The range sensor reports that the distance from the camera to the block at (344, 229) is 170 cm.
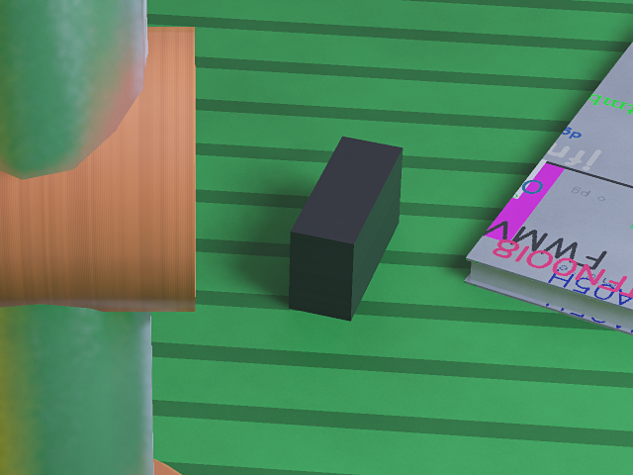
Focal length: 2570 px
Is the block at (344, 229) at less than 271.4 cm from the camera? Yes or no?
Yes
